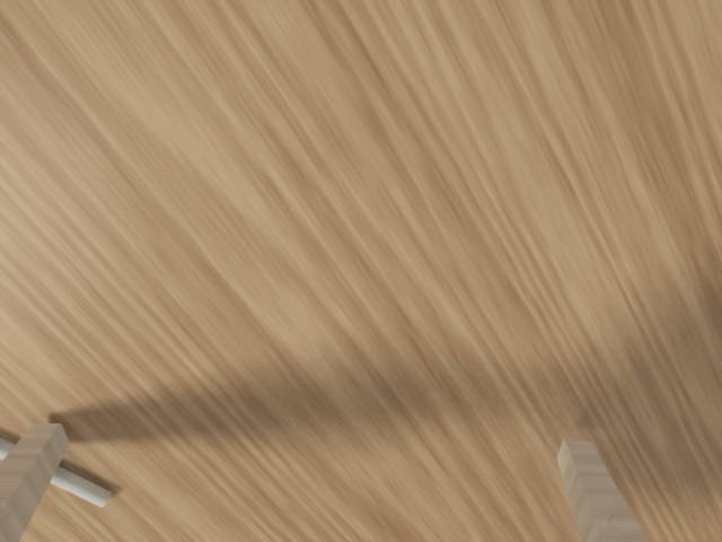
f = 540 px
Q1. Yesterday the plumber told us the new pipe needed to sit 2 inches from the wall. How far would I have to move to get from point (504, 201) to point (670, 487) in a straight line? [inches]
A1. about 3 inches

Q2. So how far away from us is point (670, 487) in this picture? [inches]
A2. about 5 inches

